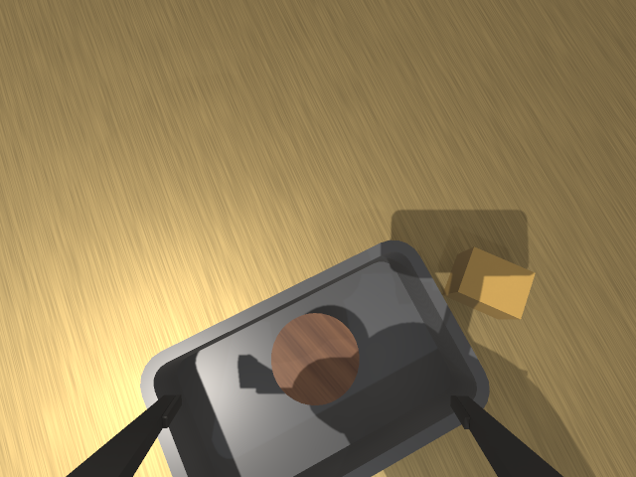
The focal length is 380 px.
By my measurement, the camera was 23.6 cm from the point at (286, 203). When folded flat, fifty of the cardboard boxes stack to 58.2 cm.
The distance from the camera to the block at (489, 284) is 20.4 cm.
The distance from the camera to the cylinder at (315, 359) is 18.7 cm.
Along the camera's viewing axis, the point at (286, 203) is 23.6 cm out.
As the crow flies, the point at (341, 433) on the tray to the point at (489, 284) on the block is 11.4 cm.
